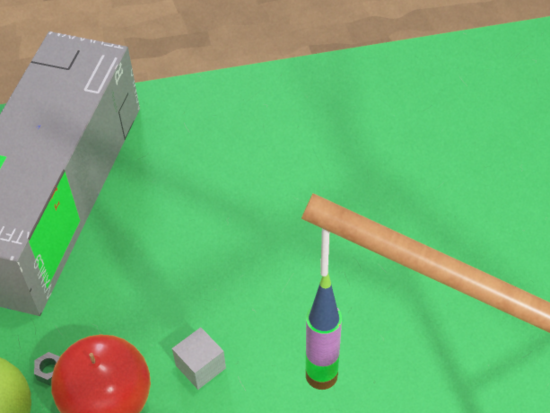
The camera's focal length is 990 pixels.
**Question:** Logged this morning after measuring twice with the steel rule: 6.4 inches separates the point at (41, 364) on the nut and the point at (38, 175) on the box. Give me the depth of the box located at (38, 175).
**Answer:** 34 inches.

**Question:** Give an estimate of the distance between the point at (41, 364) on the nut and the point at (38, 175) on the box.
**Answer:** 6.4 inches.

